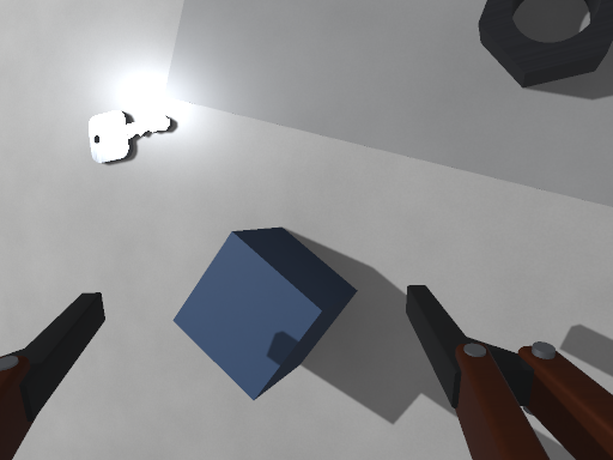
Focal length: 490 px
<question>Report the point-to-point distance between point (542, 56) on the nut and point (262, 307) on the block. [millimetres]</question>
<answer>119</answer>
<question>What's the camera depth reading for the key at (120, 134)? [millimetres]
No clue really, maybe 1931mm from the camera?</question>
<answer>234</answer>
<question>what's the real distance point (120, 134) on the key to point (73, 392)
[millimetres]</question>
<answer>137</answer>
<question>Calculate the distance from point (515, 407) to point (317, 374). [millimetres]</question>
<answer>125</answer>
